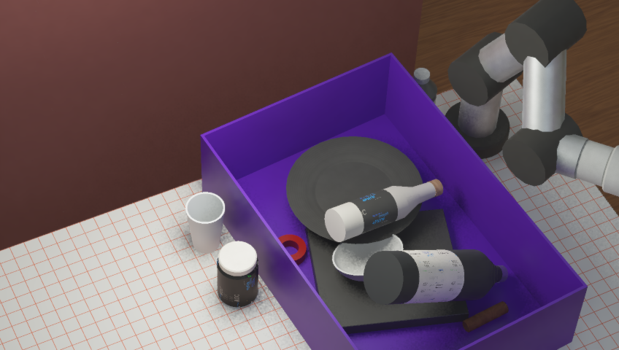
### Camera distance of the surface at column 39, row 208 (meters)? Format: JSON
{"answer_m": 3.5}

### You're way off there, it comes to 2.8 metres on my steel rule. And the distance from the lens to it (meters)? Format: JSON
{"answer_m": 2.8}

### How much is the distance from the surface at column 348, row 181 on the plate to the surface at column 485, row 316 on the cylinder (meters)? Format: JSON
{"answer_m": 0.3}

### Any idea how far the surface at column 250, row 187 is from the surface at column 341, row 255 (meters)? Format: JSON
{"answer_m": 0.2}

